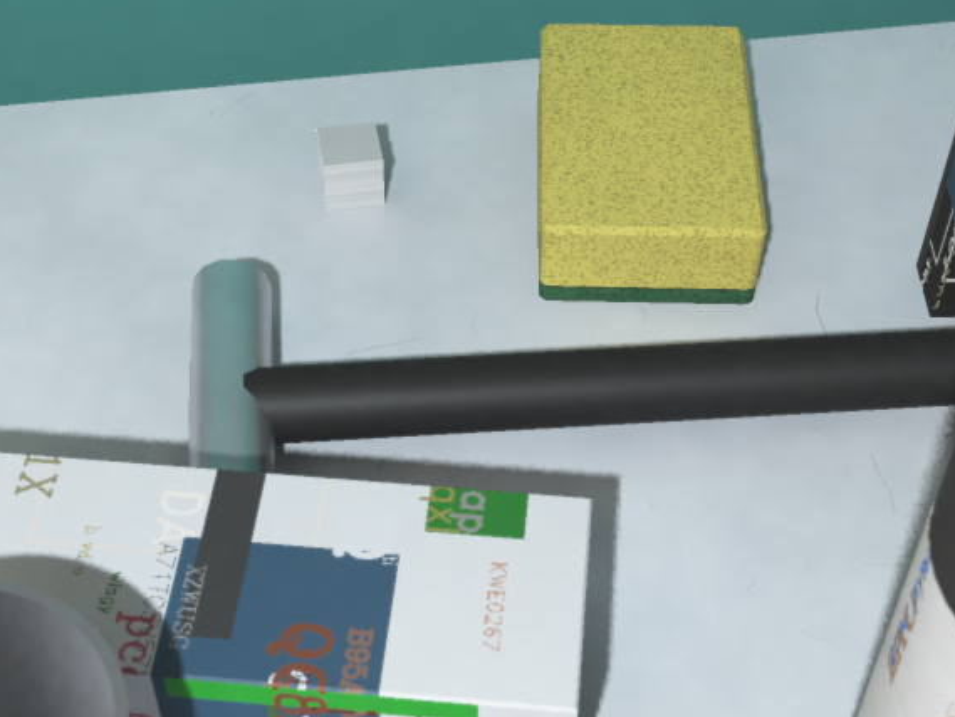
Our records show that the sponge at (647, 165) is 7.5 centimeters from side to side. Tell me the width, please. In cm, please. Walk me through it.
True size = 7.5 cm (given)
No estimate is needed, so the answer is 7.5 cm.
